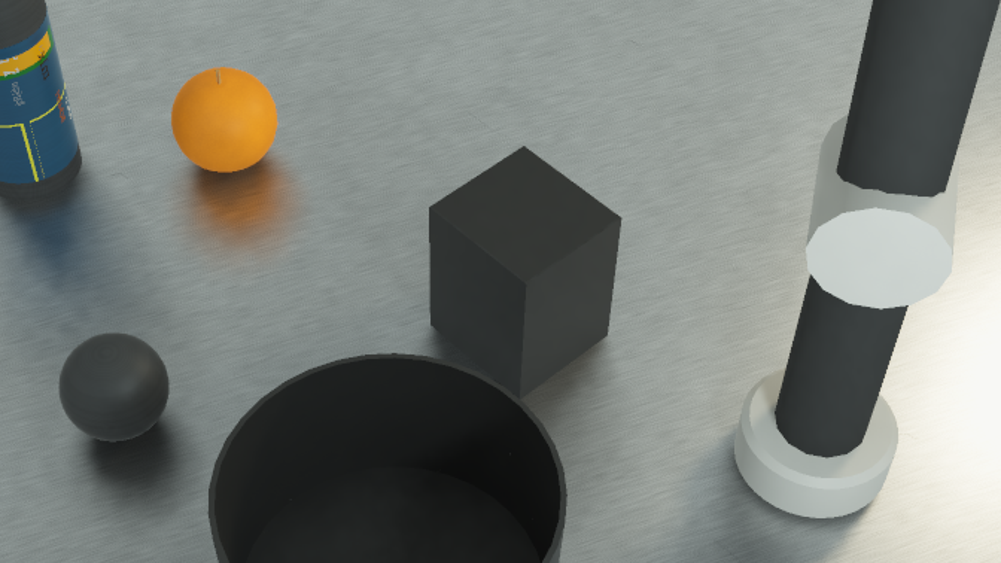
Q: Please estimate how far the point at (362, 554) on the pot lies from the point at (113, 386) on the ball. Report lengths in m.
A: 0.16 metres
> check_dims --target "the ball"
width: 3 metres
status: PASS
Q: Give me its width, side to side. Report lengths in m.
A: About 0.058 metres, going by the photo. Is 3 metres a typo?
